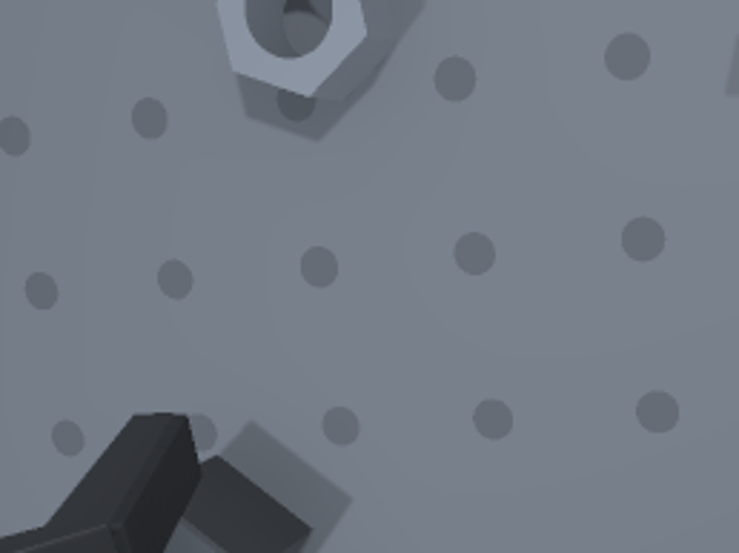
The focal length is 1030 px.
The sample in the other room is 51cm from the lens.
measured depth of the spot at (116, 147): 32.3cm
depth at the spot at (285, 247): 30.5cm
